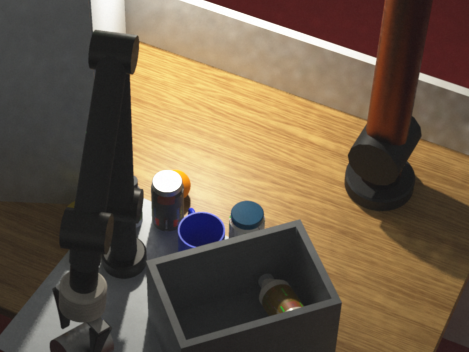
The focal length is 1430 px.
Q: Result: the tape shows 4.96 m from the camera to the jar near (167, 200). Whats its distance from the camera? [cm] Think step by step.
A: Distance from the camera ≈ 496.0 cm (from the question)
So the depth is 496.0 cm.
